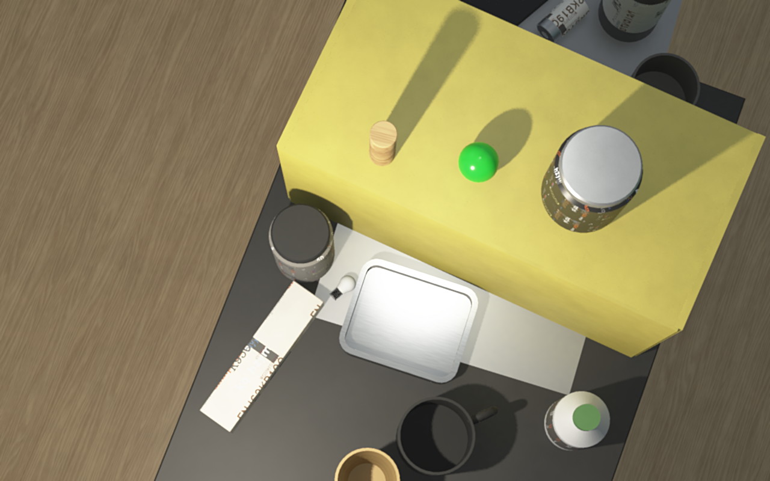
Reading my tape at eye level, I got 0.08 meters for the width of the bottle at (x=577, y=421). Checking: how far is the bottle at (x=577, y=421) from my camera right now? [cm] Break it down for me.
Actual size = 8.0 cm (as stated)
Endpoints: (564, 397), (589, 446)
Apparent size = √((589 − 564)² + (446 − 397)²) = 55 px
Focal length ≈ 1590 px
Depth = focal length × actual size ÷ apparent size = 1590 × 8.0 ÷ 55 = 231.3 cm
